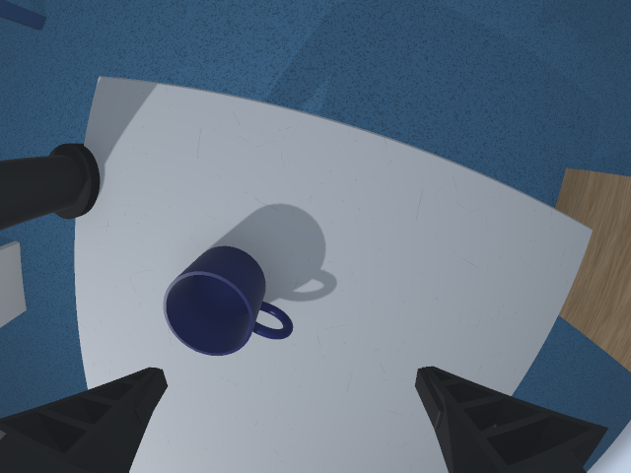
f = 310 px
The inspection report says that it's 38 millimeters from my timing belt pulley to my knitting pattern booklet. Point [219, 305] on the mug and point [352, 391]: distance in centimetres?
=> 20.1cm.
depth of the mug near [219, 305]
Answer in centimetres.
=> 32.8cm.
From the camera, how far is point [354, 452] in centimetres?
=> 40cm.
